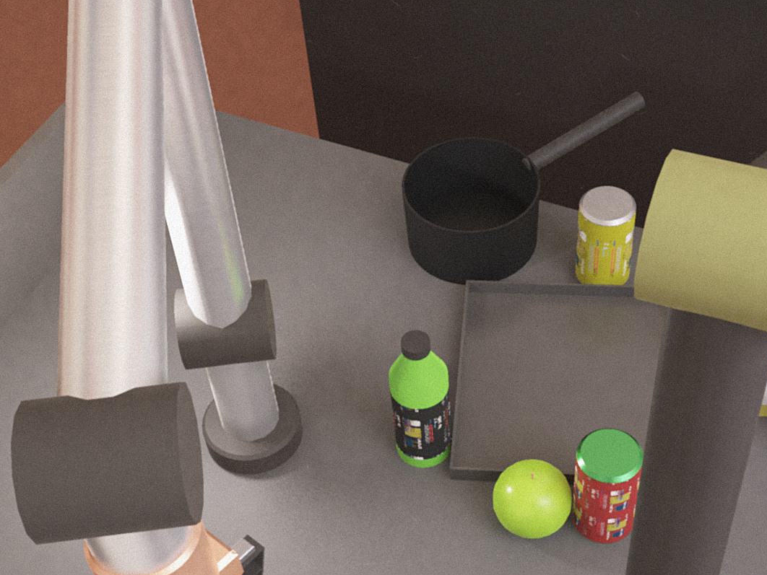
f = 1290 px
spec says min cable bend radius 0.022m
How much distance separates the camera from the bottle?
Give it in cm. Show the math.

True span ≈ 6.0 cm
Endpoints: (391, 401), (449, 396)
Apparent span = √((449 − 391)² + (401 − 396)²) = 58 px
Depth = focal length × true span / apparent span = 1290 × 6.0 / 58 = 133.4 cm
